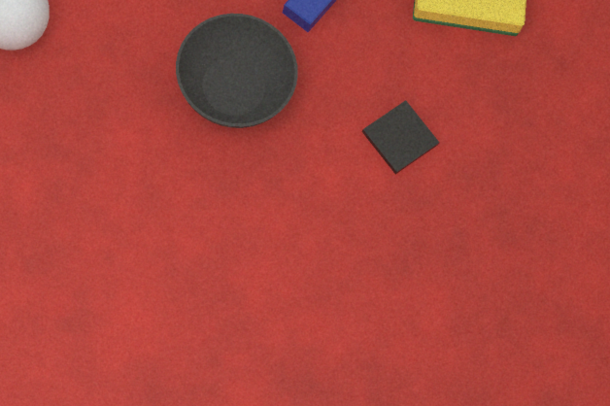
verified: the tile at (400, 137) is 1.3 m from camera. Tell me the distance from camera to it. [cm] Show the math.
Depth ≈ 130.0 cm (as stated)
There's nothing to calculate: the depth is 130.0 cm.
